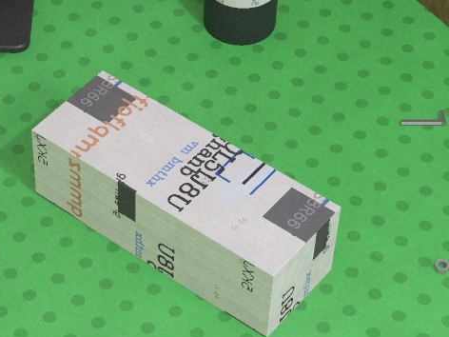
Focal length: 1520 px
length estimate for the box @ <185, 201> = 22.5 cm
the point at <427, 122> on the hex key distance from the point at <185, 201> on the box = 24.6 cm
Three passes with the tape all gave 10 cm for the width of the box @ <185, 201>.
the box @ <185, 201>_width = 10 cm
